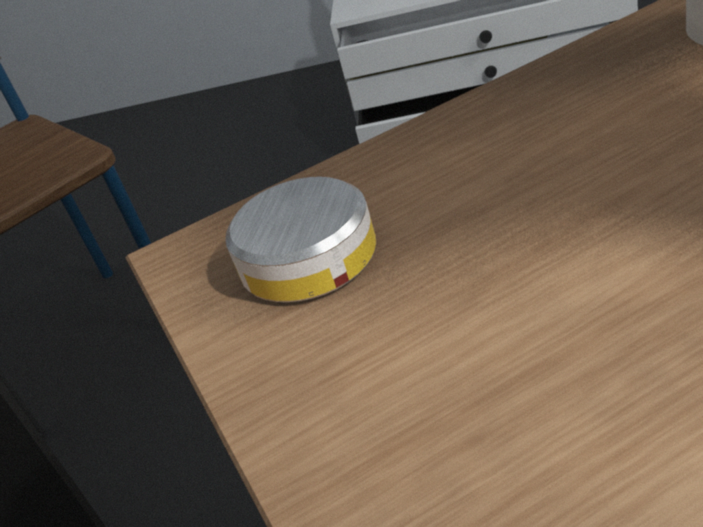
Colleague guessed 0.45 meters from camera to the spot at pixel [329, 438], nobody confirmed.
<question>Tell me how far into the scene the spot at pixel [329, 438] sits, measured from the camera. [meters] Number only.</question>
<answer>0.38</answer>
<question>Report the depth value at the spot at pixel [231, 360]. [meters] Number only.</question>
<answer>0.44</answer>
